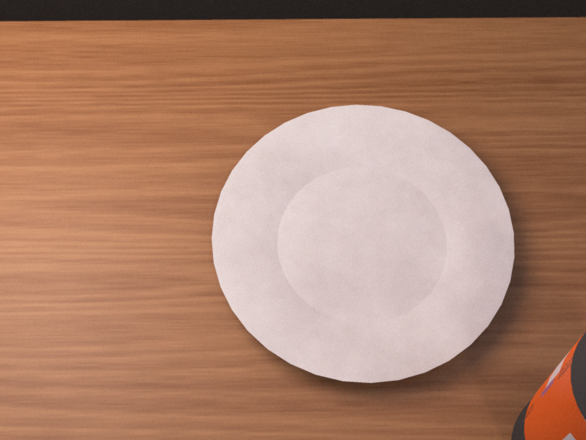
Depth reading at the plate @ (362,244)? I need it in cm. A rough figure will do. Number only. 70
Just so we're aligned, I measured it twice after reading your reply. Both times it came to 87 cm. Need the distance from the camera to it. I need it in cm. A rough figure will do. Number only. 87
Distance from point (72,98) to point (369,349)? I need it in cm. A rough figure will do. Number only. 35
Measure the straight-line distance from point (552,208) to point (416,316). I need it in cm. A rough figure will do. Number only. 16
